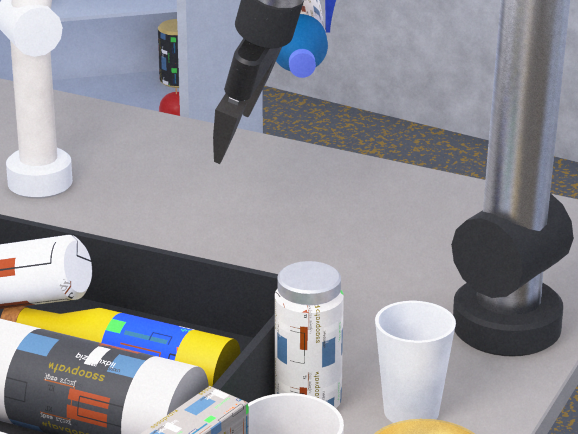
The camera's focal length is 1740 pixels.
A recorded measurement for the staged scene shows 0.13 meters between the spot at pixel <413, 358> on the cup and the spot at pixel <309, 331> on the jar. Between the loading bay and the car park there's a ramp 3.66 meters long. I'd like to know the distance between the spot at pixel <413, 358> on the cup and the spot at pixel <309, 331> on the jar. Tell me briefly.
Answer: It comes to 0.13 meters.
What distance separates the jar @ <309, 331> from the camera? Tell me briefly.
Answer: 2.11 meters from the camera.
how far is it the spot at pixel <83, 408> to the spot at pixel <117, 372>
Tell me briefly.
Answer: I get 0.06 meters.
